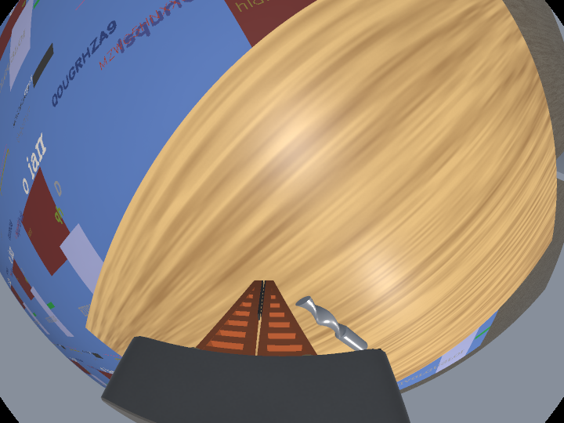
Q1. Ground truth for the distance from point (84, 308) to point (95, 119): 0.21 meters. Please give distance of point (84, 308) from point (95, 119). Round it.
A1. 0.21 meters

